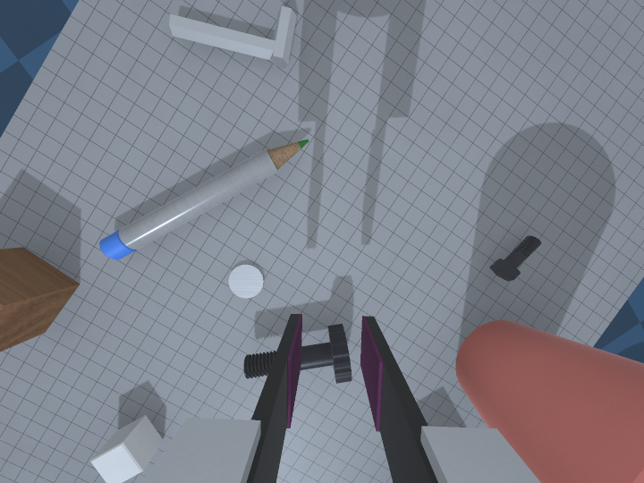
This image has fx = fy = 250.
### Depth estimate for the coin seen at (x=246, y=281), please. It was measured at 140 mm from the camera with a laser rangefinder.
140 mm

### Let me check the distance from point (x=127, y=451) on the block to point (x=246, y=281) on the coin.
about 104 mm

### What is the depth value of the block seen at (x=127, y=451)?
about 127 mm

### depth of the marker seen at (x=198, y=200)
about 124 mm

